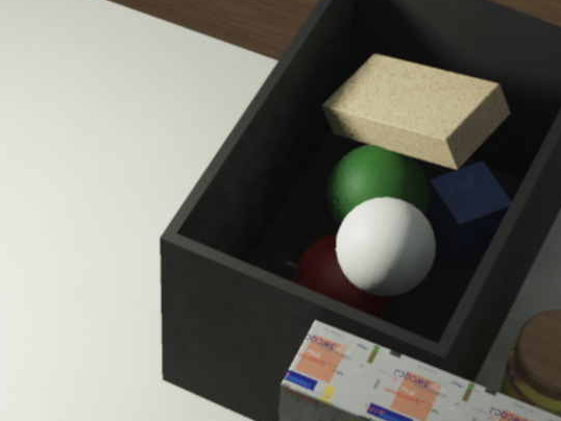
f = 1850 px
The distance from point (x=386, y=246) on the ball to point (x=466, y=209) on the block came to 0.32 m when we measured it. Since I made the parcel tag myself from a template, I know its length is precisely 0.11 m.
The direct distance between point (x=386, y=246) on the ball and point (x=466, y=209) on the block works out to 0.32 m.
